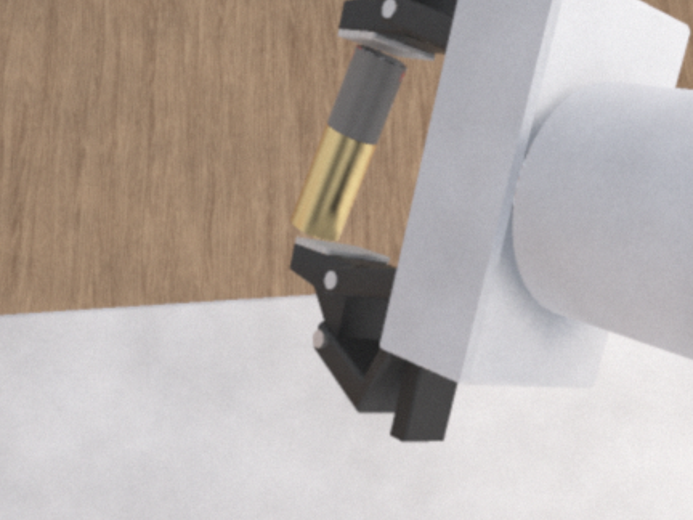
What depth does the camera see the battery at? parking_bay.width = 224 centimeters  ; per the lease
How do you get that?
Real size: about 1.4 cm
Edges: (323, 134), (372, 153)
Size in pixels = sqrt((372 - 323)^2 + (153 - 134)^2) = 53 px
Focal length: about 980 px
Depth = focal length * real size / size in pixels = 980 * 1.4 / 53 = 25.9 cm
